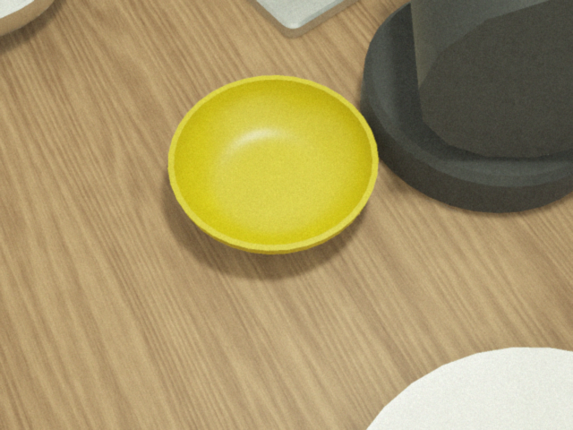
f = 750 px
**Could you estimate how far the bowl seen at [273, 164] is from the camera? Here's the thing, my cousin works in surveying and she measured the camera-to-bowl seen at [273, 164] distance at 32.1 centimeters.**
32.1 centimeters

